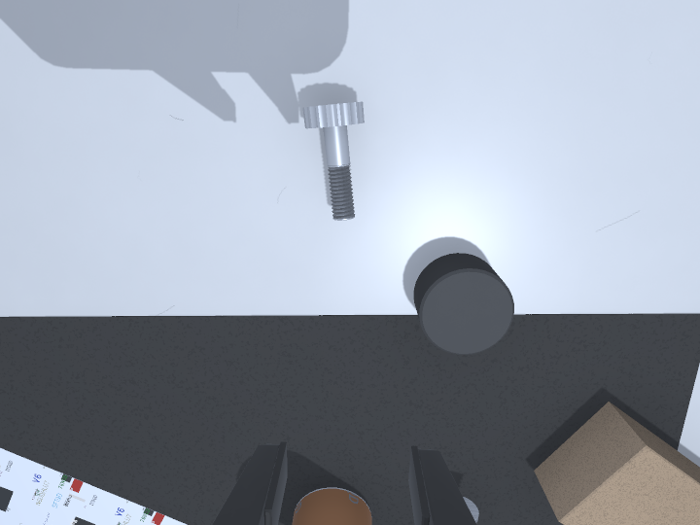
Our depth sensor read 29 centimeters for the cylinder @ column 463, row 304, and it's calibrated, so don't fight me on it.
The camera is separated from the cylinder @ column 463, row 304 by 29 centimeters.
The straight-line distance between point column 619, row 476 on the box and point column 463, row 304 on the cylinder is 16.4 centimeters.
